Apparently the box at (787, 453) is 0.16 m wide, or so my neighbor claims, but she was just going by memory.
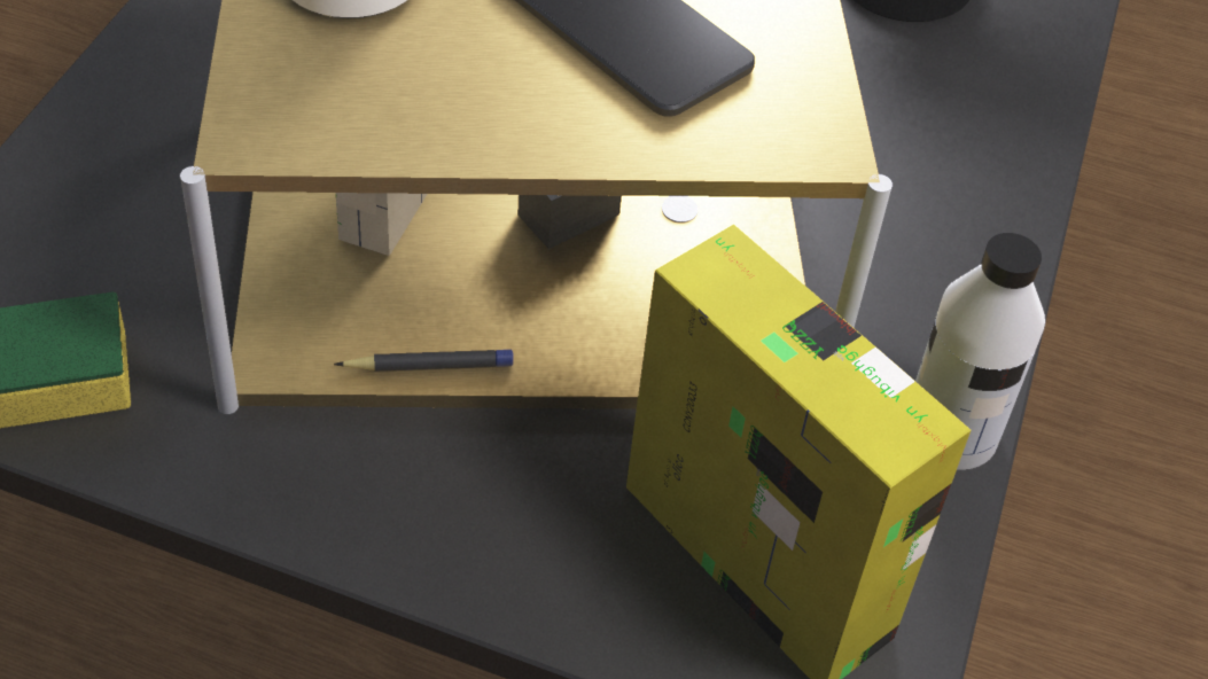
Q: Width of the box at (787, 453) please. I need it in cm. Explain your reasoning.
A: Depth ≈ 89.0 cm
Opposite edges: (650, 304), (915, 580)
Size in the image = √((915 − 650)² + (580 − 304)²) = 383 px
Focal length ≈ 1700 px
Real size = depth × size in the image / focal length = 89.0 × 383 / 1700 = 20.1 cm
